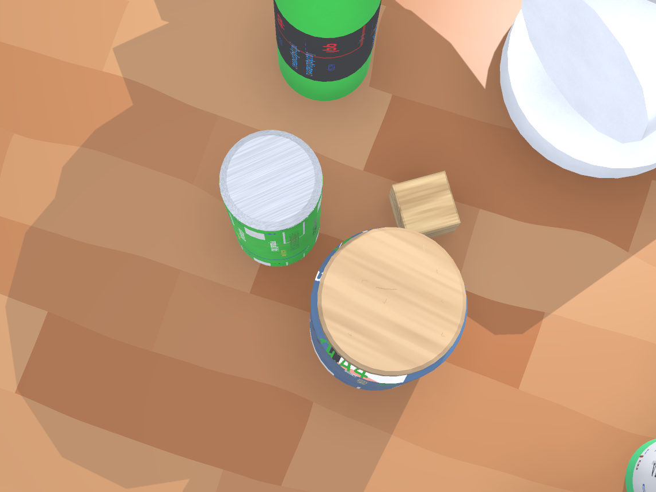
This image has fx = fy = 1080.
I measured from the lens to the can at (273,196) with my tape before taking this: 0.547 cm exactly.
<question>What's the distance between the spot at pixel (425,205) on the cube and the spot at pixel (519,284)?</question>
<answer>0.083 m</answer>
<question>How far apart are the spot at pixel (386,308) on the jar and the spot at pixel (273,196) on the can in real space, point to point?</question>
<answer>0.082 m</answer>
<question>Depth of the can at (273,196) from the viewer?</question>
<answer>About 0.547 m, going by the photo. Is 0.547 cm a typo?</answer>
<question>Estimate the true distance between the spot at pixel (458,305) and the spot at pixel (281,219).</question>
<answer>0.098 m</answer>
